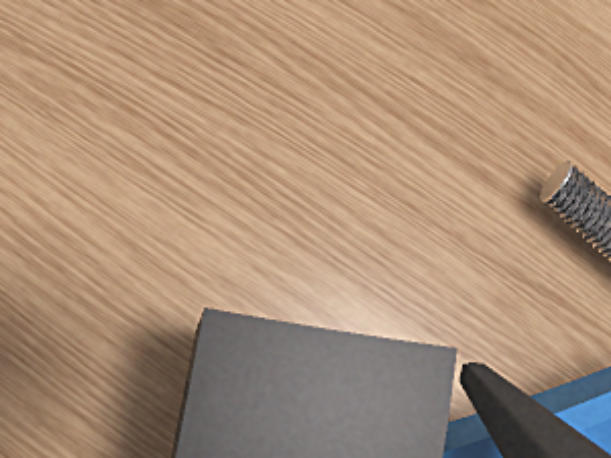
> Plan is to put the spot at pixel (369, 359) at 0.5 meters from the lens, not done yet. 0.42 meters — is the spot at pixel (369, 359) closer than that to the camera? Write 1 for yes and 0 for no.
1
